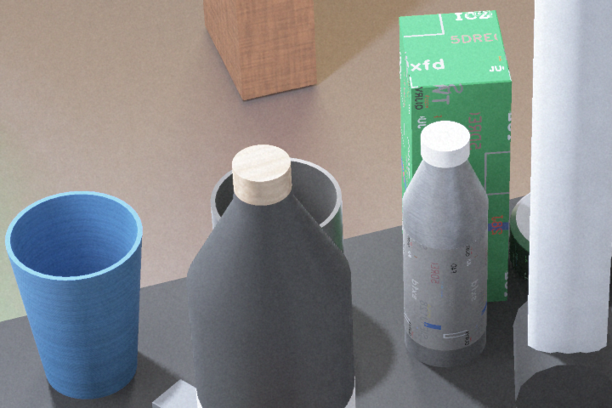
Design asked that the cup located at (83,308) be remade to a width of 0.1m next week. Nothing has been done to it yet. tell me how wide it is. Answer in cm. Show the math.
Distance from the camera: about 148.7 cm
Endpoints: (20, 292), (138, 297)
Size in pixels = sqrt((138 - 20)^2 + (297 - 292)^2) = 118 px
Focal length: about 2380 px
True size = distance from the camera * size in pixels / focal length = 148.7 * 118 / 2380 = 7.4 cm
